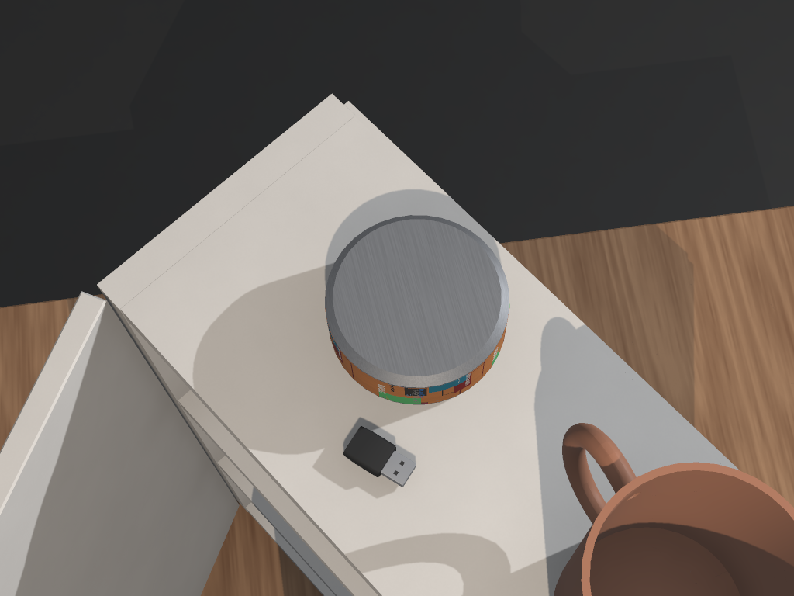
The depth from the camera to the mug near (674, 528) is 22 inches.
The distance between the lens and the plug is 23 inches.
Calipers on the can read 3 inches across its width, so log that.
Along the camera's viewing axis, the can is 21 inches out.
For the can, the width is 3 inches.
